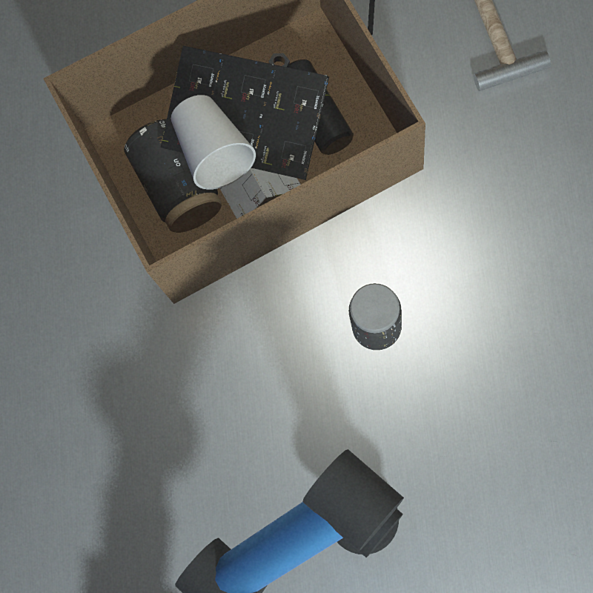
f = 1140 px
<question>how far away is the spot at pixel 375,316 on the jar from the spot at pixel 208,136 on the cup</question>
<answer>I'd say 31 cm.</answer>
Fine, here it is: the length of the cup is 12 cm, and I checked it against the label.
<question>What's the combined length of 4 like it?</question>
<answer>Going by the figure you gave, it's 48 cm.</answer>
